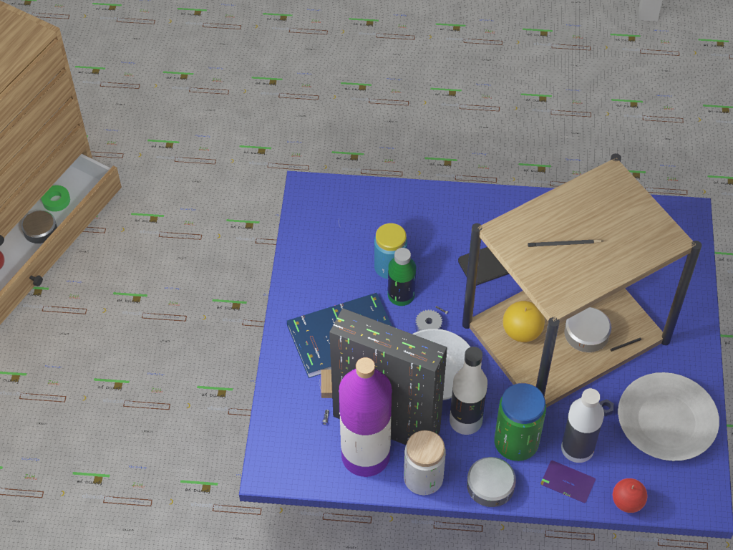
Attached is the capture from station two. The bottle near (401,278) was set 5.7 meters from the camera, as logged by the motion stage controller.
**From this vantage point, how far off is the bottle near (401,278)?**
5.7 meters

